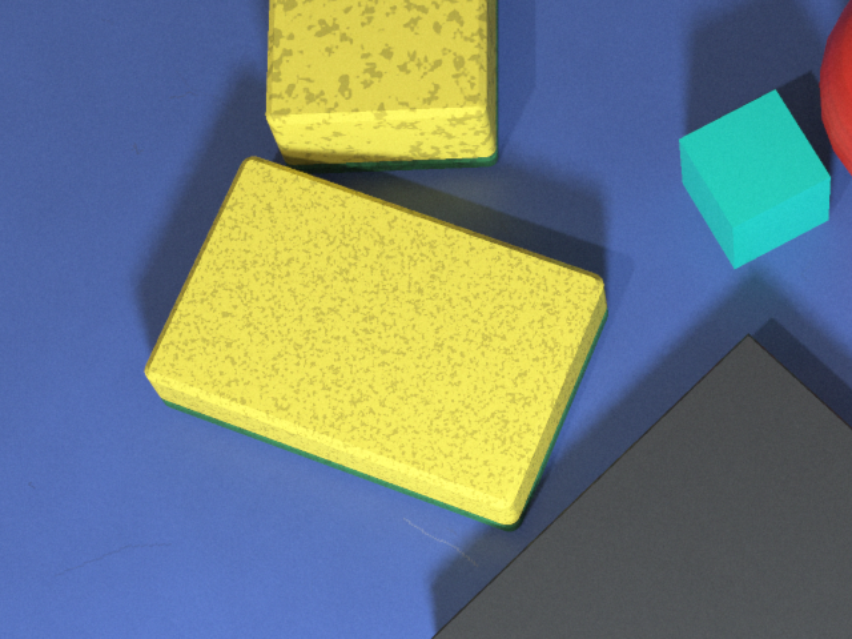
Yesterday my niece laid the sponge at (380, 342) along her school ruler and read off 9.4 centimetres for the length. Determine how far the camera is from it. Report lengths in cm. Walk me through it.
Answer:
True span = 9.4 cm (given)
Edges: (192, 270), (569, 409)
Span in pixels = sqrt((569 - 192)^2 + (409 - 270)^2) = 402 px
Focal length ≈ 2640 px
Depth = focal length * true span / span in pixels = 2640 * 9.4 / 402 = 61.7 cm
